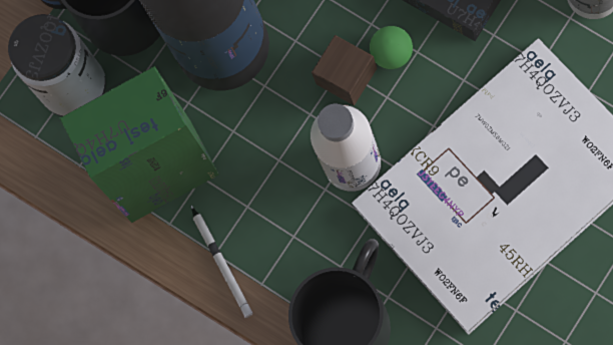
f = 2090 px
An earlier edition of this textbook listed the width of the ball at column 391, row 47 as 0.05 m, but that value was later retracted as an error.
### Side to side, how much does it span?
0.04 m

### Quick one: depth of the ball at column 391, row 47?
1.91 m

